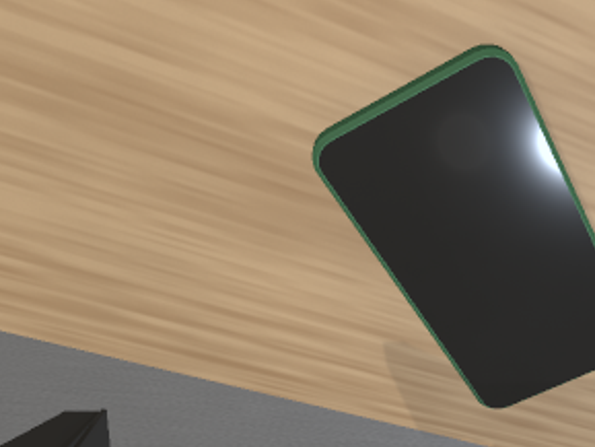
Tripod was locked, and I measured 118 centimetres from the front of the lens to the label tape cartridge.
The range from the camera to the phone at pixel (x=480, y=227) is 18 centimetres.
